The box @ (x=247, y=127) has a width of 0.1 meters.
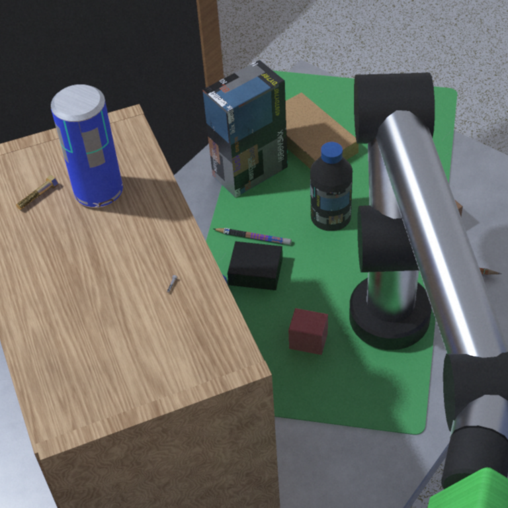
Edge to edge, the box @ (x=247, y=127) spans 0.1 meters.
